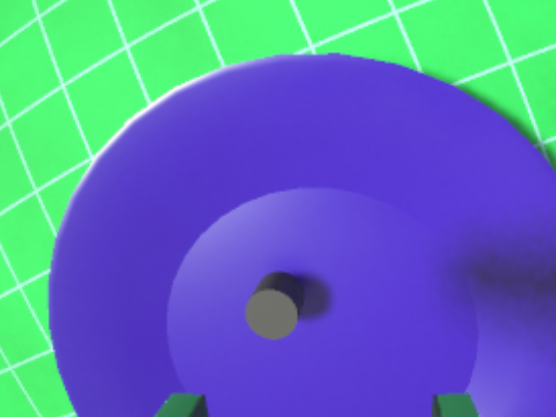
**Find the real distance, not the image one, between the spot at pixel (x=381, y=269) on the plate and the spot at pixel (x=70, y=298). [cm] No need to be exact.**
~12 cm

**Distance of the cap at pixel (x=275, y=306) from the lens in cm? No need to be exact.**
19 cm, roughly.

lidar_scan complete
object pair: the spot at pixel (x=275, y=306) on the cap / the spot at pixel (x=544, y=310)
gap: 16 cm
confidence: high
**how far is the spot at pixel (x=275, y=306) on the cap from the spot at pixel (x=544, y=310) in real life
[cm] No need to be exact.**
Based on your figure, 16 cm.

